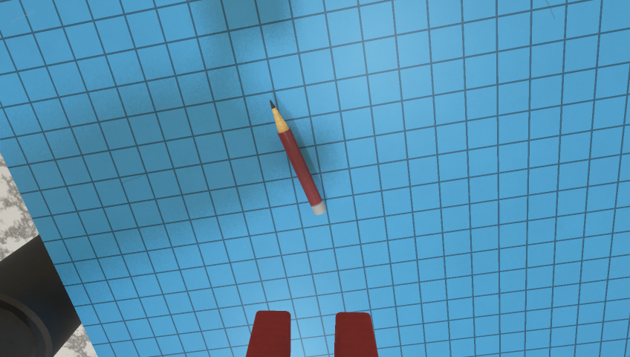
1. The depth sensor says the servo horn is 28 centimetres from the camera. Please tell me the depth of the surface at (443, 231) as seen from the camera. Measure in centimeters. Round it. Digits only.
28
